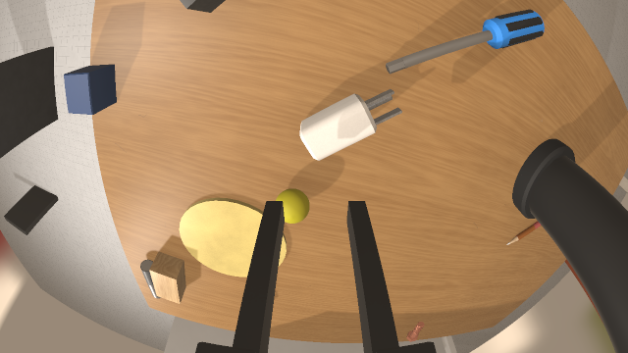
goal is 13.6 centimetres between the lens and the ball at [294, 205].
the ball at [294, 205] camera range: 16.7 centimetres
